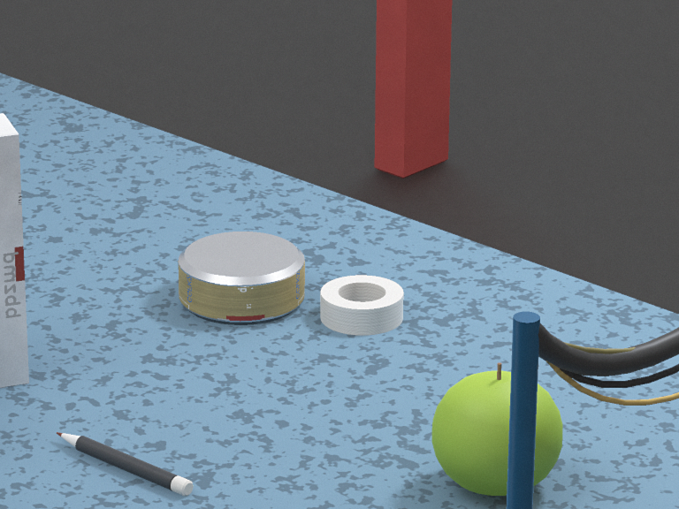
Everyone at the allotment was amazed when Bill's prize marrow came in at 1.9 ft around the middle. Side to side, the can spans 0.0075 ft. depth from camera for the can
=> roughly 6.5 ft
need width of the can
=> That 0.0075 ft doesn't fit this picture. I'd estimate 0.3 ft.
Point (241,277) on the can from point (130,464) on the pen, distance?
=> roughly 0.7 ft
